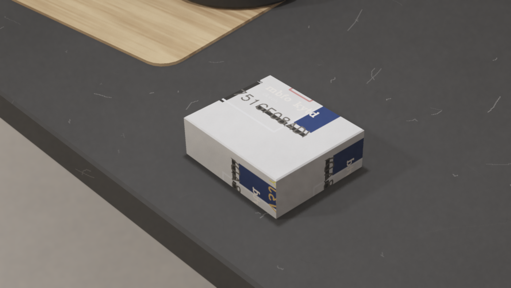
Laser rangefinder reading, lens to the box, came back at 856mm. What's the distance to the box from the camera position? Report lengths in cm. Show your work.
Distance: about 85.6 cm (given)
There's nothing to calculate: the depth is 85.6 cm.
